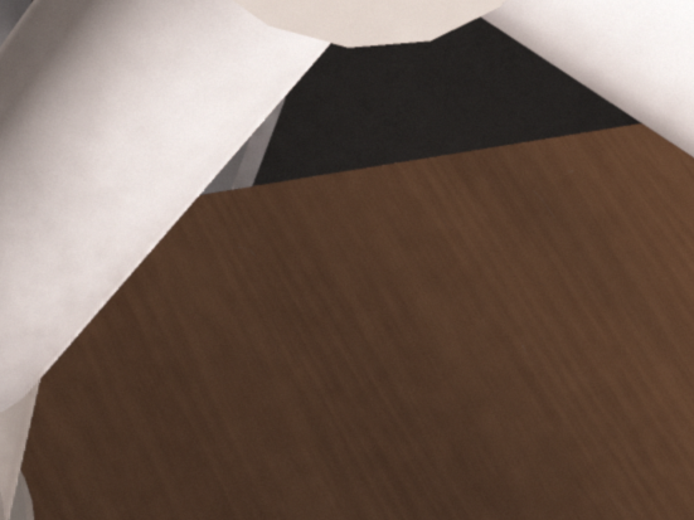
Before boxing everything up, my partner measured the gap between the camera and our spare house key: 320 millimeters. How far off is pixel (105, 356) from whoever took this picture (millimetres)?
Approximately 1009 millimeters.
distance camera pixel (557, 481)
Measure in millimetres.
Approximately 1038 millimeters.
